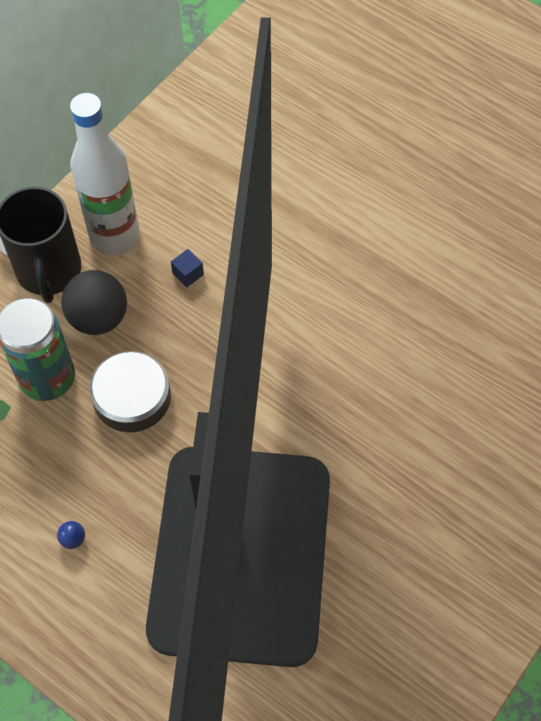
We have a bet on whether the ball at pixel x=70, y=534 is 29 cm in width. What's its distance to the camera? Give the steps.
Actual size ≈ 2.7 cm
Opposite edges: (57, 535), (84, 535)
Apparent size = 84 - 57 = 27 px
Focal length ≈ 1130 px
Distance = focal length * actual size / apparent size = 1130 * 2.7 / 27 = 113.0 cm
